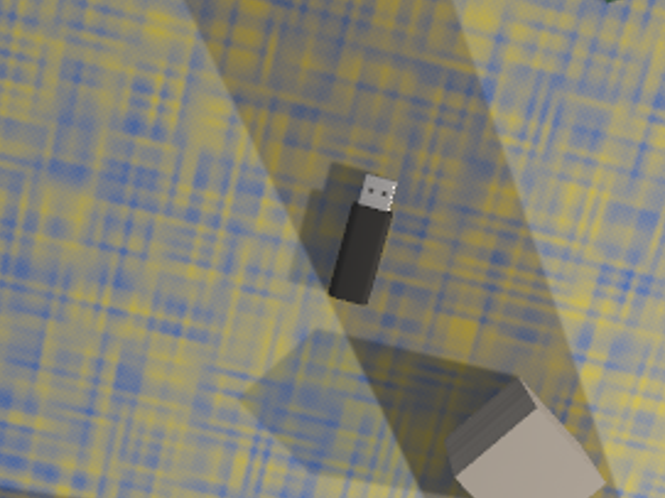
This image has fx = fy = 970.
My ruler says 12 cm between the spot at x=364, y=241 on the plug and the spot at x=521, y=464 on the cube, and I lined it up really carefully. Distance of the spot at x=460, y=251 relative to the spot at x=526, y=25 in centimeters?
About 10.4cm
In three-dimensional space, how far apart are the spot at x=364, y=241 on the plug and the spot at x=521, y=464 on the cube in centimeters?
12cm
